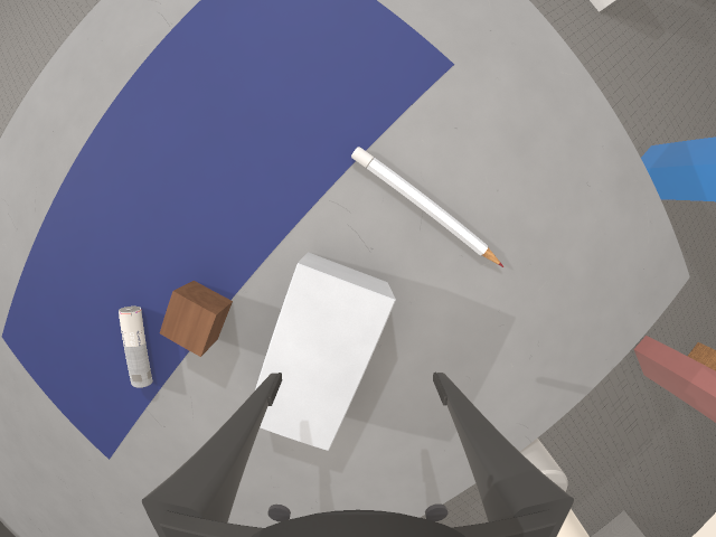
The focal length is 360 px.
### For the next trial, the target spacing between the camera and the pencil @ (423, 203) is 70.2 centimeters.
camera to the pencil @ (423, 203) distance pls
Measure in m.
0.251

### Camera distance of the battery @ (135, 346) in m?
0.256

